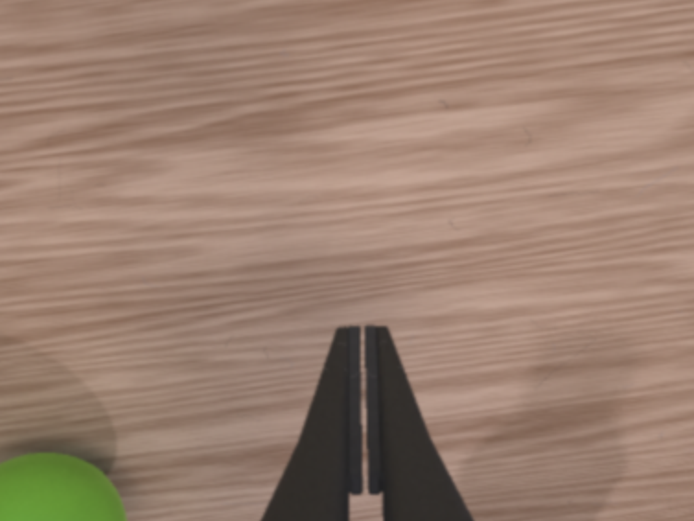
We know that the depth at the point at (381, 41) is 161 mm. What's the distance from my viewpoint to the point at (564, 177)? about 187 mm
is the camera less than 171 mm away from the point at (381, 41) yes
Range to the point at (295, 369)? about 228 mm
